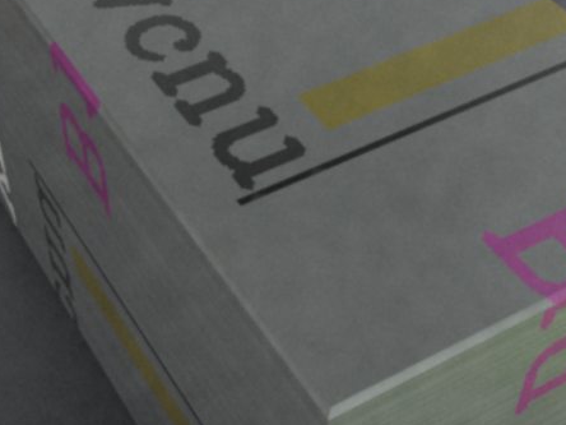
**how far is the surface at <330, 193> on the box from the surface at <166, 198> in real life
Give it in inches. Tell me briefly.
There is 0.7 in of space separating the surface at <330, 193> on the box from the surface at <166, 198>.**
It comes to 0.7 in.

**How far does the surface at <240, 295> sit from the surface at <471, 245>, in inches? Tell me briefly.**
I get 1 in.

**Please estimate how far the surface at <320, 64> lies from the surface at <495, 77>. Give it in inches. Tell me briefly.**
0.8 in

